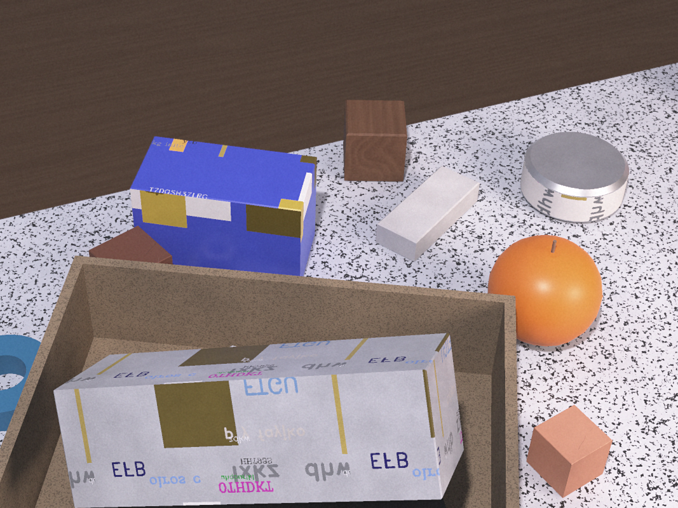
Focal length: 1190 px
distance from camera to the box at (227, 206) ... 85.9 cm
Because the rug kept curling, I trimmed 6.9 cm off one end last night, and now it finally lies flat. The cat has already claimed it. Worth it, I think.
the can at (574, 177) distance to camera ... 95.9 cm
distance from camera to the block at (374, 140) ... 97.3 cm
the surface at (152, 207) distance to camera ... 87.2 cm
